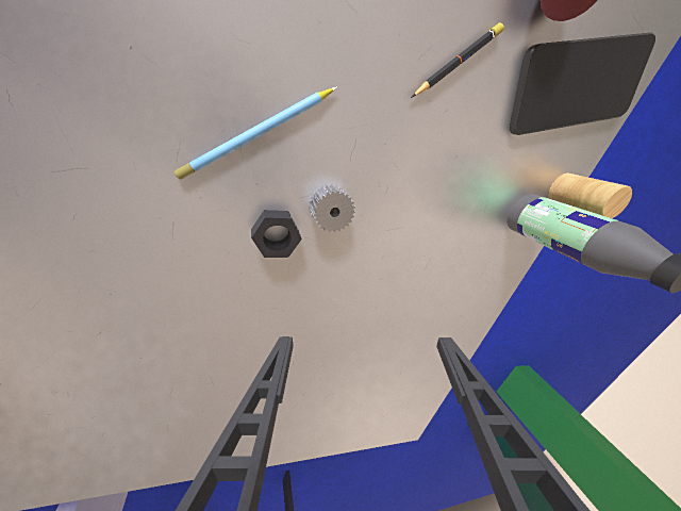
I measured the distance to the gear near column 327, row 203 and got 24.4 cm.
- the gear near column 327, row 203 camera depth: 24.4 cm.
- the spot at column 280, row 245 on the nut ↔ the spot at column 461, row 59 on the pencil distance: 23.1 cm.
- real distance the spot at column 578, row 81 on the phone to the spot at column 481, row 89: 11 cm.
